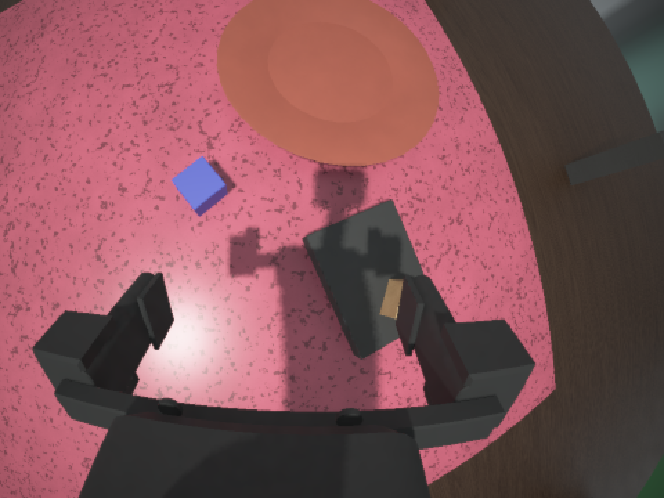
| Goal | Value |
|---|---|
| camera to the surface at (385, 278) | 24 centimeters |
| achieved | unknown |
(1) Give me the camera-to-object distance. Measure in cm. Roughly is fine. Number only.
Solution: 26
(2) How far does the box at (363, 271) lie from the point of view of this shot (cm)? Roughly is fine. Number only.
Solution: 26
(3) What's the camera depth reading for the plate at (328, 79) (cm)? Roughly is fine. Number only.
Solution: 29
